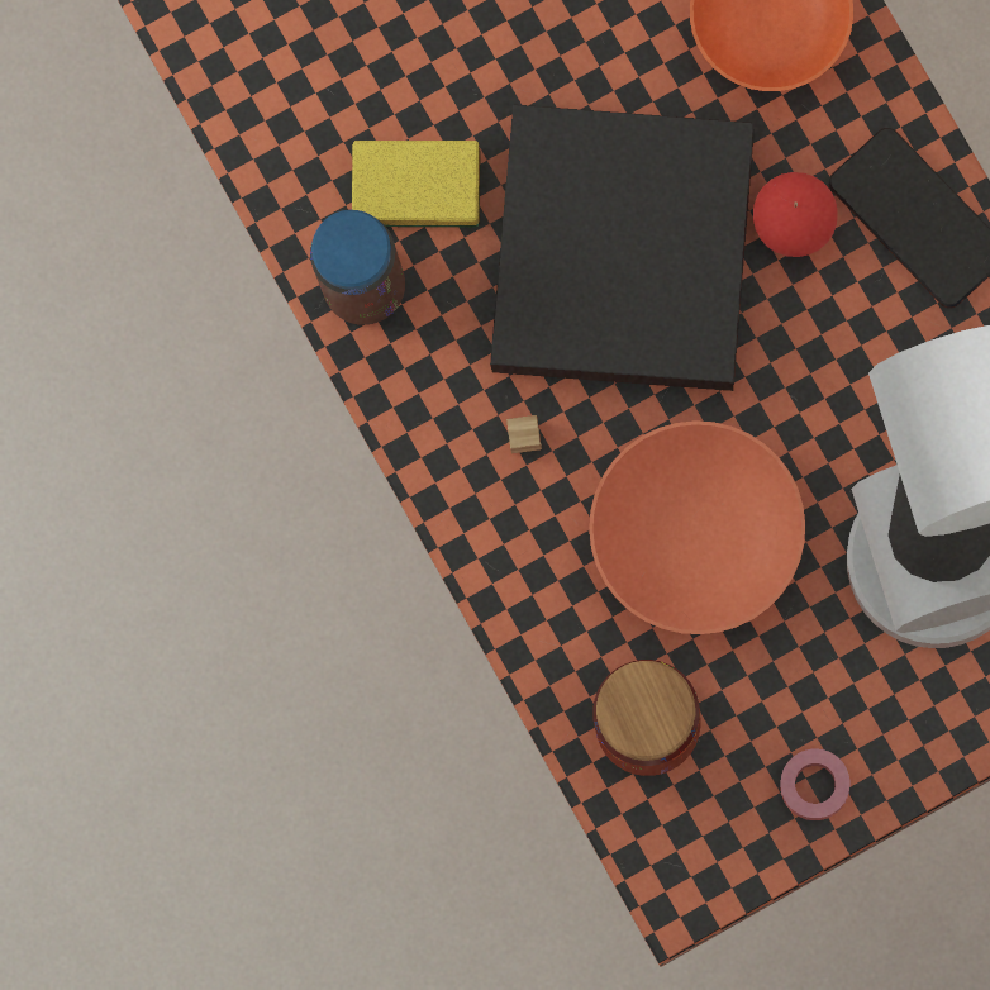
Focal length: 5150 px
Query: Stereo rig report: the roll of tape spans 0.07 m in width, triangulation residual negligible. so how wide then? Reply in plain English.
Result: The physical width of the roll of tape comes out to 0.07 m.
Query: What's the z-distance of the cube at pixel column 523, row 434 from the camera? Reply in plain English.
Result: The cube at pixel column 523, row 434 sits 5.34 m from the camera.
